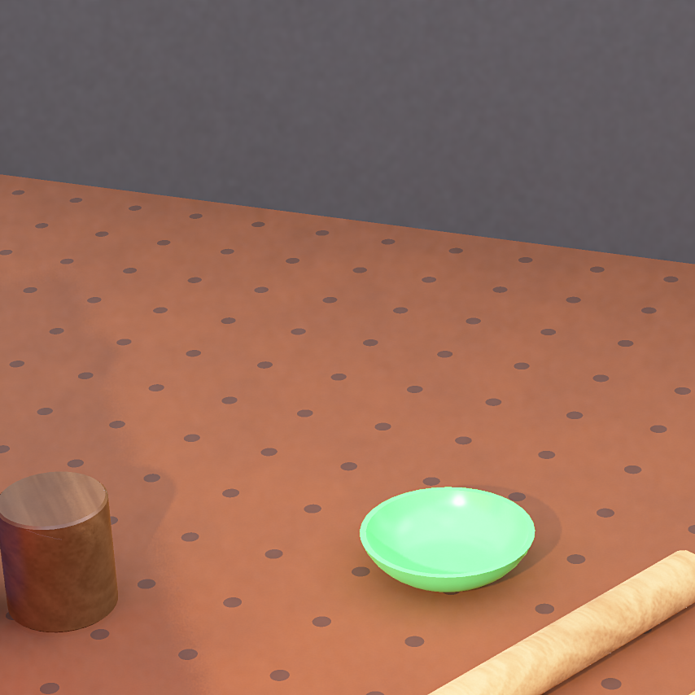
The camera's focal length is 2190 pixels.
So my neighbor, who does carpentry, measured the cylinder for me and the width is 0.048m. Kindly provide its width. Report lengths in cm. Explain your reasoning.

Actual size = 4.8 cm (given)
So the width is 4.8 cm.
